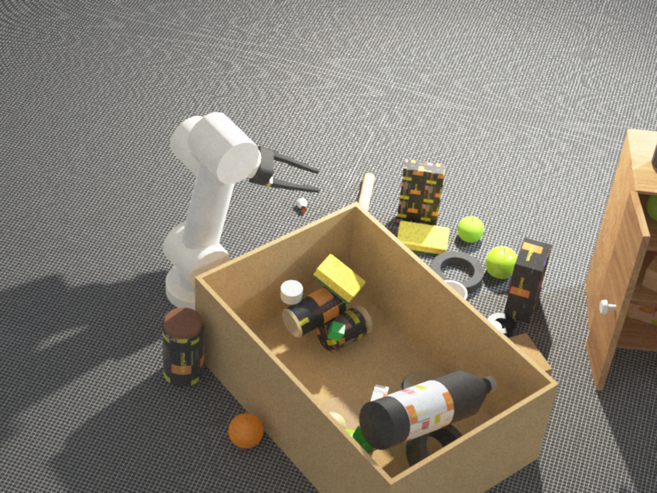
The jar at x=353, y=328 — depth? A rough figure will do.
That's 2.8 m.
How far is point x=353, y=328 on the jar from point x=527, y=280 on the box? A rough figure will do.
Straight line: 0.4 m.
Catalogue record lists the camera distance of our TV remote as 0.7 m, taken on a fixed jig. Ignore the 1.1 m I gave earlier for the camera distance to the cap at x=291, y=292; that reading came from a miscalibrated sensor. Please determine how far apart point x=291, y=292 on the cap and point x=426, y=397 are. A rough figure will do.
roughly 0.4 m
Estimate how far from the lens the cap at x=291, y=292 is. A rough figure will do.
2.7 m.
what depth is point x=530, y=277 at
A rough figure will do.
Its depth is about 2.8 m.
